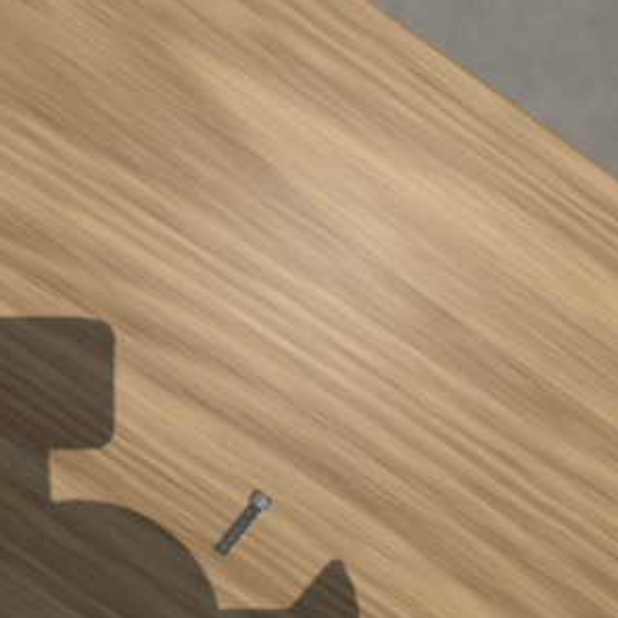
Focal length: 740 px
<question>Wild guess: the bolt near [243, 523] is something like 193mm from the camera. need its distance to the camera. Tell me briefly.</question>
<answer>Somewhere near 223mm.</answer>
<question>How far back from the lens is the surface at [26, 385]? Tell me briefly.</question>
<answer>About 220mm from the camera.</answer>
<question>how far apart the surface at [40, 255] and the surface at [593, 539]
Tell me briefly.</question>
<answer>Approximately 196mm.</answer>
